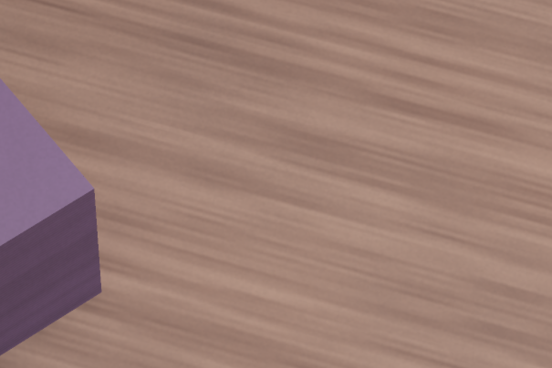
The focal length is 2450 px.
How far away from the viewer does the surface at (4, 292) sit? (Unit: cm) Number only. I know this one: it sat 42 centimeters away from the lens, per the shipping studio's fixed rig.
42
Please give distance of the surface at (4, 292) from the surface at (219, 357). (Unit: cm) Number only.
4.2
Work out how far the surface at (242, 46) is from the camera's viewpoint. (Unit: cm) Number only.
47.4
